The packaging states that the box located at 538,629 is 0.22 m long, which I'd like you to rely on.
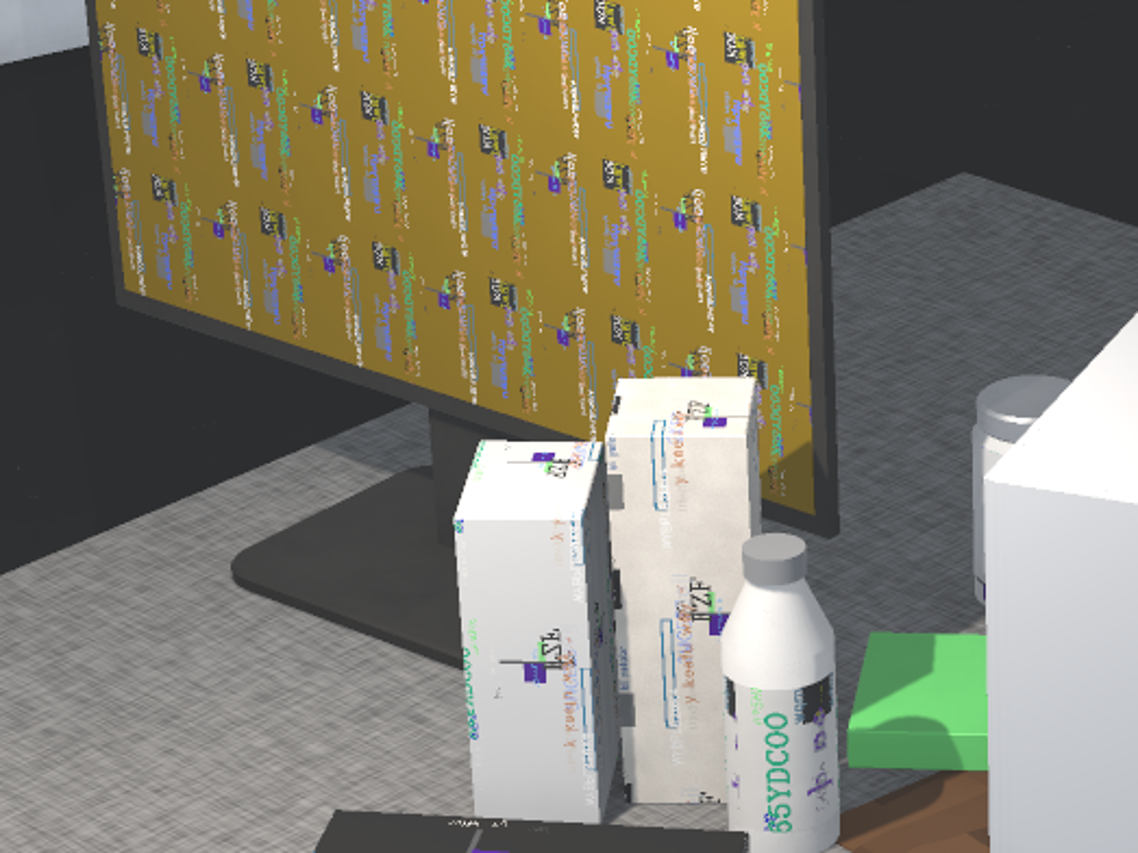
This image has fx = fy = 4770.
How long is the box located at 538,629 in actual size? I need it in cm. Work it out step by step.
True size = 22.0 cm, as given
Answer: 22.0 cm
